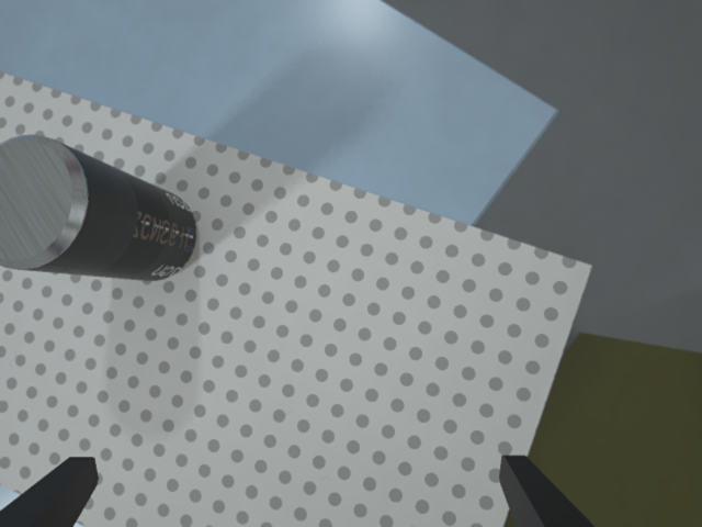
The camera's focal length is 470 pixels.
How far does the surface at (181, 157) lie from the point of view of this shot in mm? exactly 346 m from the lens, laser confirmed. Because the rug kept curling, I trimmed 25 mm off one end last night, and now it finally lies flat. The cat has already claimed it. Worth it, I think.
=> I think there's been a mix-up: it looks like 346 mm, not 346 m.
